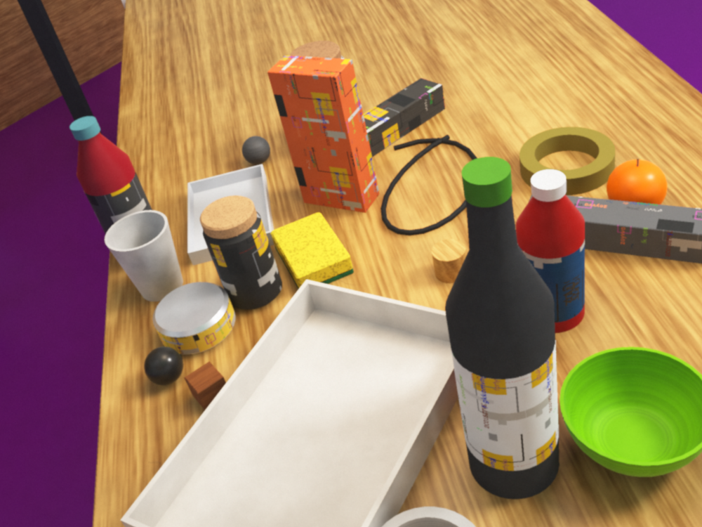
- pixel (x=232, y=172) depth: 108 cm
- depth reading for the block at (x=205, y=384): 77 cm
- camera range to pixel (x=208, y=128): 123 cm
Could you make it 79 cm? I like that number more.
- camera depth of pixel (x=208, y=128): 123 cm
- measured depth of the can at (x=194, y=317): 84 cm
